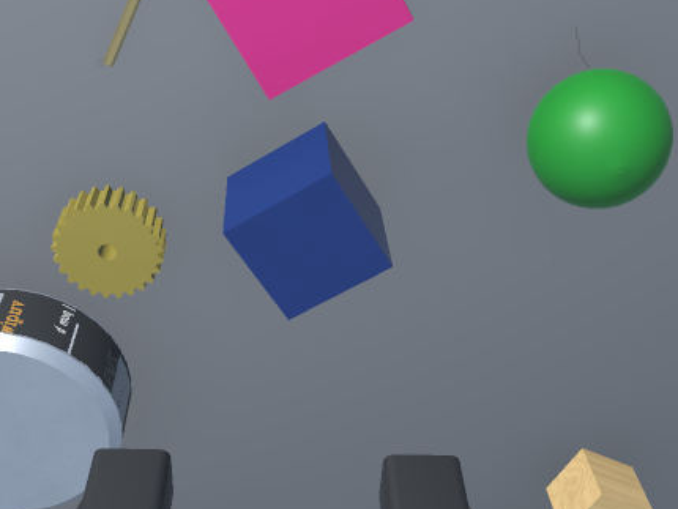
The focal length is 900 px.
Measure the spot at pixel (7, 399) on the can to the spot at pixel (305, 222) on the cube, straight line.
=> It comes to 12.5 centimetres.
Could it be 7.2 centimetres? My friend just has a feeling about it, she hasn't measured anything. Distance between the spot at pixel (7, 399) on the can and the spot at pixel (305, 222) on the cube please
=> Just about 12.5 centimetres.
